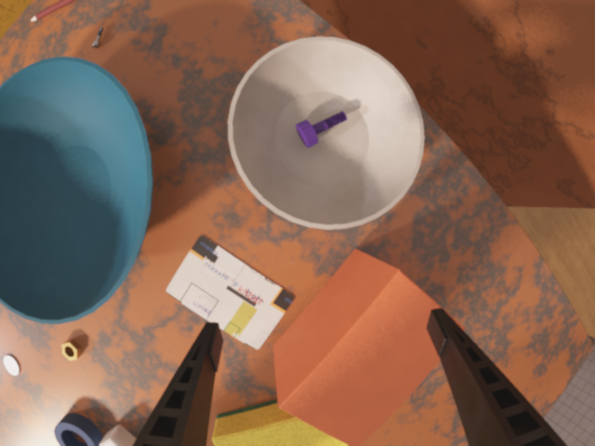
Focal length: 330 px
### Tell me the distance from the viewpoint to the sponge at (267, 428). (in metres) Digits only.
0.21

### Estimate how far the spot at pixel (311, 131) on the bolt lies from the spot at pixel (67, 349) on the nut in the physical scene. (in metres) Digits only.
0.27

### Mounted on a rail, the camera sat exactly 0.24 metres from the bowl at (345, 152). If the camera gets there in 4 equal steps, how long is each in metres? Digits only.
0.06

